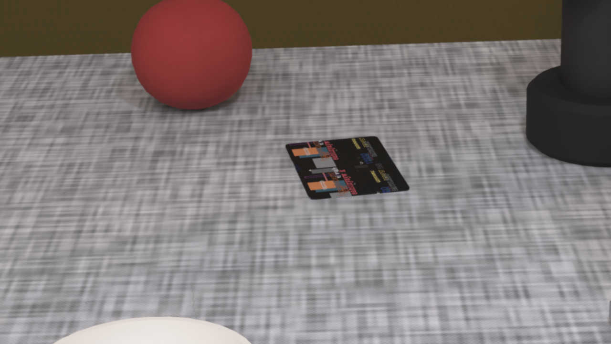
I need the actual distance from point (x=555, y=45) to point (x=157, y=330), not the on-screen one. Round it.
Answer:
Approx. 0.5 metres
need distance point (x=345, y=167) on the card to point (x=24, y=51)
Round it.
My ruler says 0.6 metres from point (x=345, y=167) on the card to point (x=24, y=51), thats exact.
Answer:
0.6 metres
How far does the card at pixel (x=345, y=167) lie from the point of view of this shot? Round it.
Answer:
Approx. 0.82 metres
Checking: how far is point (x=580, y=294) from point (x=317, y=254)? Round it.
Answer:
Approx. 0.13 metres
